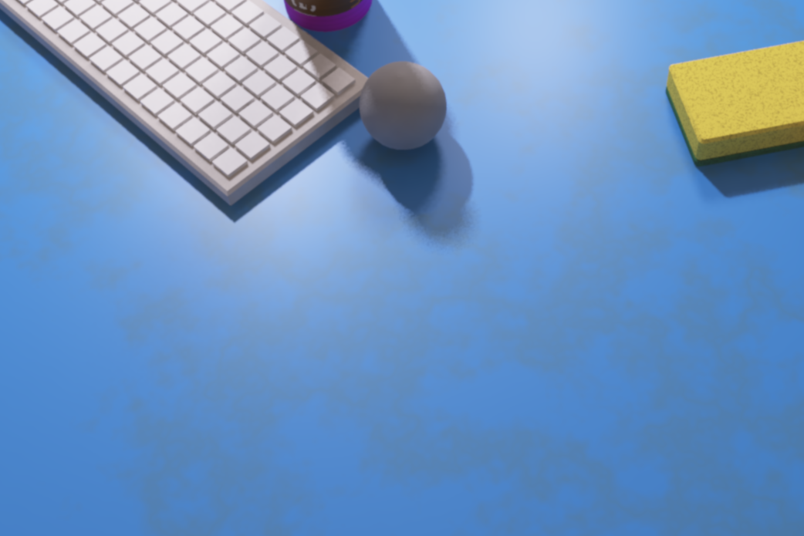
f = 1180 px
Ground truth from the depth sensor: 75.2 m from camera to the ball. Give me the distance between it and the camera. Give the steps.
75.2 m can't be right, so I'll go by the picture.
Actual size ≈ 5.5 cm
Edges: (359, 105), (446, 105)
Size in pixels = 446 − 359 = 87 px
Depth = focal length × actual size ÷ size in pixels = 1180 × 5.5 ÷ 87 = 74.6 cm
